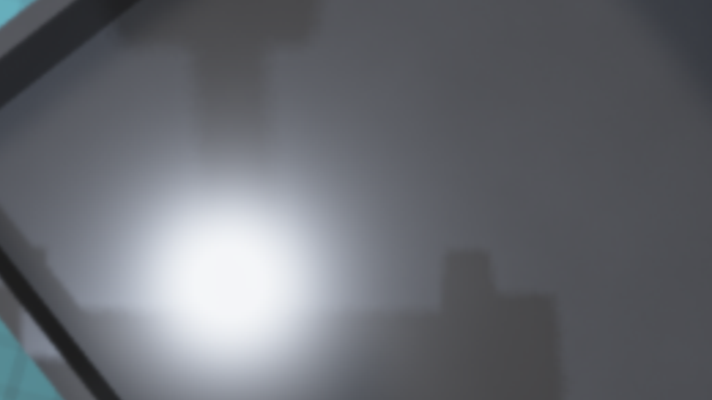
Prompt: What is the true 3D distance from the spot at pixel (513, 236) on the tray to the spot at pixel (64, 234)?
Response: Around 3.9 inches.

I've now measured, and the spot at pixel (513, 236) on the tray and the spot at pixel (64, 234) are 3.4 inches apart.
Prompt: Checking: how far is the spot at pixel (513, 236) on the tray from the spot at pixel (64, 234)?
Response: 3.4 inches.

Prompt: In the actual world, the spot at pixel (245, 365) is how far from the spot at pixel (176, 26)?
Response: Around 2.6 inches.

